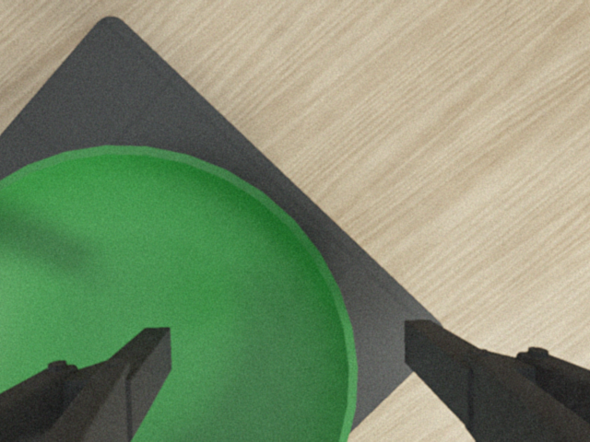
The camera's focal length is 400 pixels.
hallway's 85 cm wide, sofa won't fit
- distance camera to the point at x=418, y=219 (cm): 17.3
